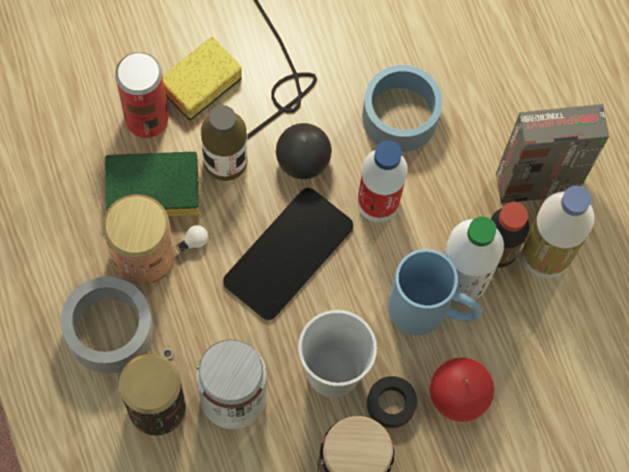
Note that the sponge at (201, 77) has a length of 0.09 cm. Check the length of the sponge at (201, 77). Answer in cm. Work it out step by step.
0.09 cm can't be right, so I'll go by the picture.
Distance ~ 184.8 cm
Opposite edges: (171, 102), (229, 54)
Apparent size = sqrt((229 - 171)**2 + (102 - 54)**2) = 75 px
Focal length ~ 1540 px
Actual size = distance * apparent size / focal length = 184.8 * 75 / 1540 = 9.0 cm
